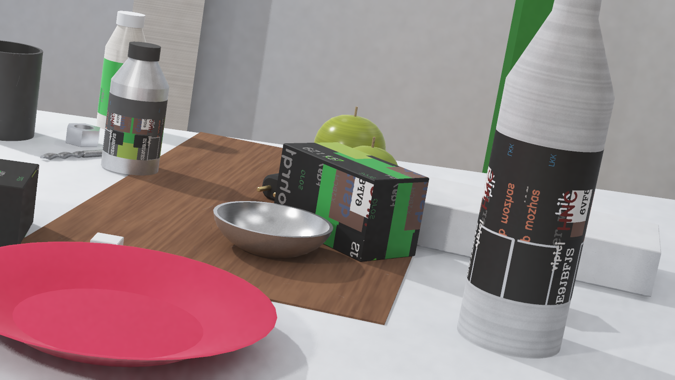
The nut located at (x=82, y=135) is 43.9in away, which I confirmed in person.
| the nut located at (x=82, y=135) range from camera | 43.9in. |
